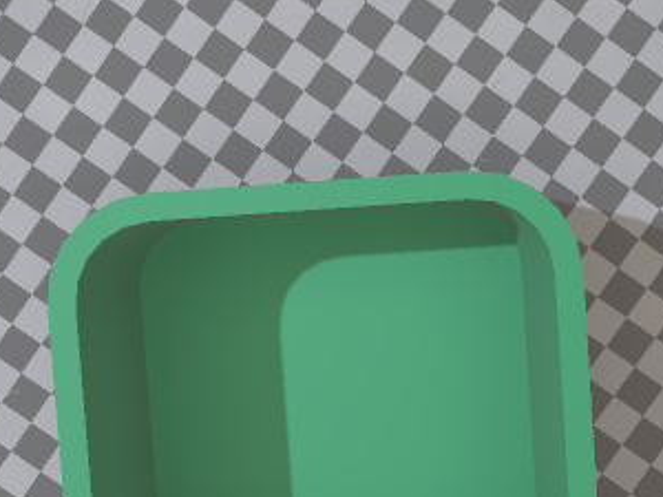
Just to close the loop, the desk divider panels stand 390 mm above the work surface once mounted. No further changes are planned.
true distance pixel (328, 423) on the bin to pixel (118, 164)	112 mm
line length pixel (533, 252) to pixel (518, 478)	85 mm
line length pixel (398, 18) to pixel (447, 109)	34 mm
